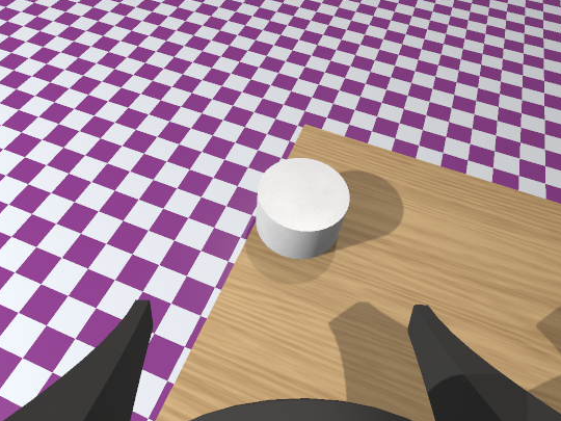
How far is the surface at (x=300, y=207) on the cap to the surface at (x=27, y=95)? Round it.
about 9 in
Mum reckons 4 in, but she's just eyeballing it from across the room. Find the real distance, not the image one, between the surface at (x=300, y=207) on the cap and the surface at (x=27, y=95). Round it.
about 9 in
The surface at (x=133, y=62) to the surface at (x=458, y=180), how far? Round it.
about 11 in
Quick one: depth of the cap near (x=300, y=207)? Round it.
about 9 in
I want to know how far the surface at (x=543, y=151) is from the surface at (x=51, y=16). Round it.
about 17 in
